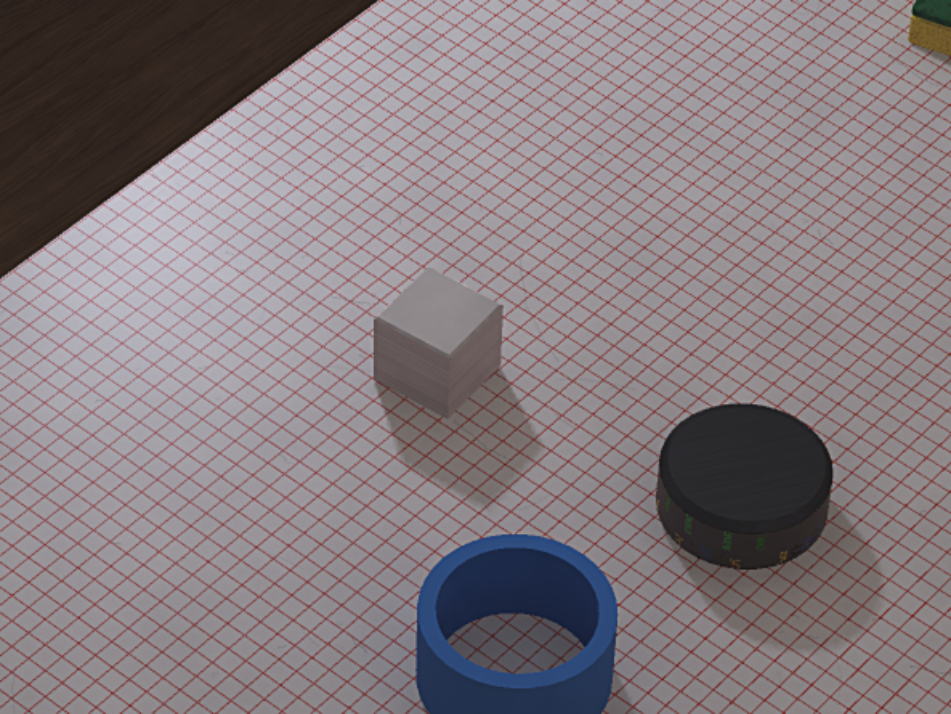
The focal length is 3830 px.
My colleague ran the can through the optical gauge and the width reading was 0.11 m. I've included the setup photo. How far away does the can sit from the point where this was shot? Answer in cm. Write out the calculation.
Real size ≈ 11.0 cm (as stated)
Edges: (657, 475), (829, 497)
Size in pixels = √((829 − 657)² + (497 − 475)²) = 173 px
Depth = focal length × real size ÷ size in pixels = 3830 × 11.0 ÷ 173 = 243.5 cm
